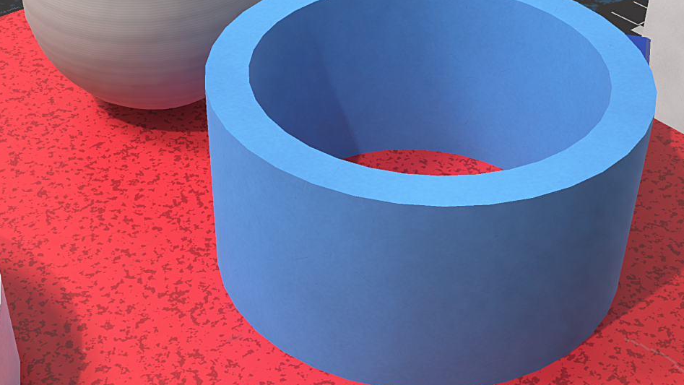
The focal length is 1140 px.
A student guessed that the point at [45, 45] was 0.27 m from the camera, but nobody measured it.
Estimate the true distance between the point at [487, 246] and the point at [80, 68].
about 0.125 m

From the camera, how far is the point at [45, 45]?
about 0.287 m

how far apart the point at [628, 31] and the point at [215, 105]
about 1.825 m

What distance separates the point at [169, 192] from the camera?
about 0.283 m

